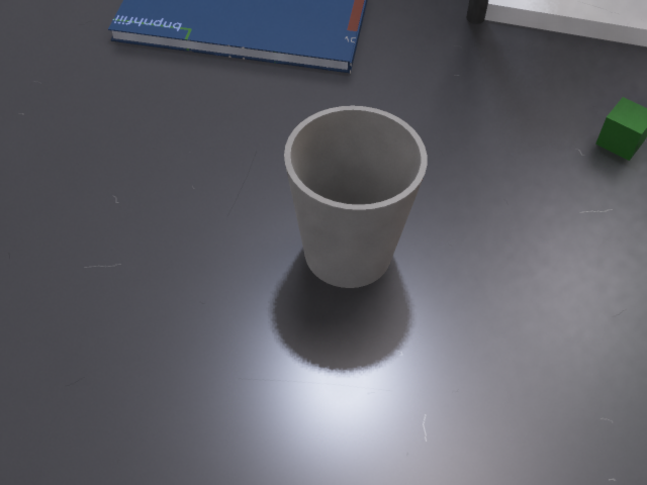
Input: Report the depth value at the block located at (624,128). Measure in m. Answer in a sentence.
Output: The depth of the block located at (624,128) is 0.49 m.
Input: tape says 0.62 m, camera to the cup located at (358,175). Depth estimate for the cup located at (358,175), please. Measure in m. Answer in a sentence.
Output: The cup located at (358,175) has a depth from the camera of 0.62 m.
